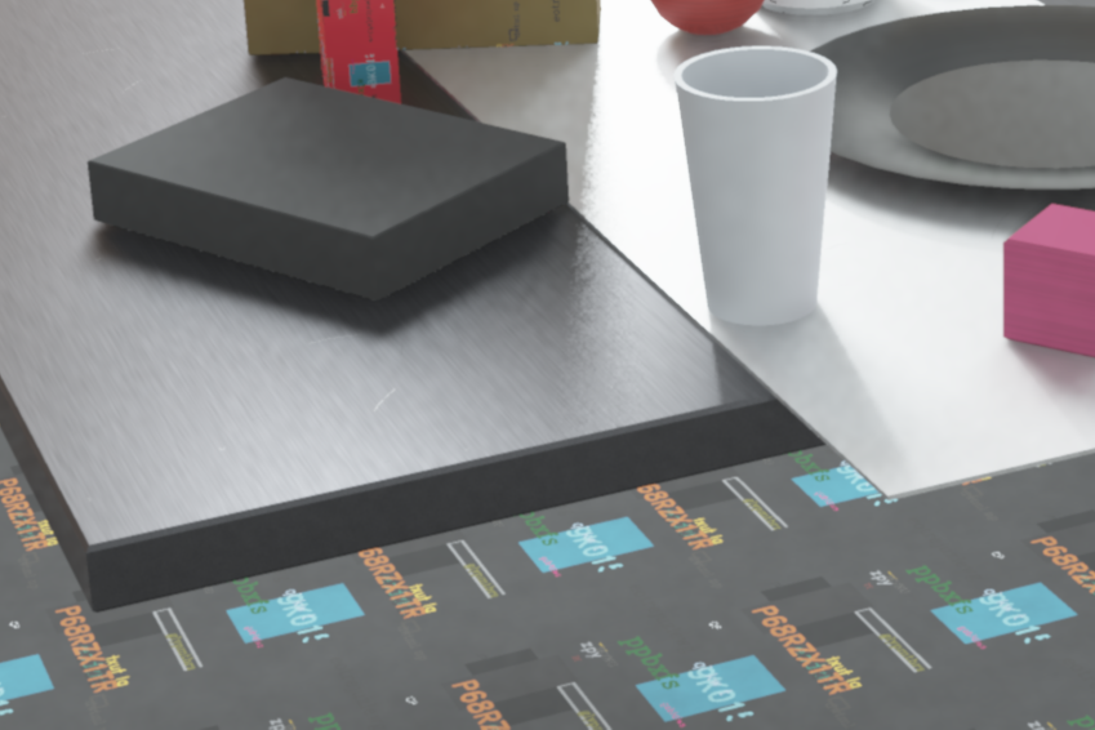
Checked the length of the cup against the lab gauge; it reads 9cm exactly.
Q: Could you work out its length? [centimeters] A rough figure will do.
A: 9cm
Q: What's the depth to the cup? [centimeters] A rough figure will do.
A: 93cm
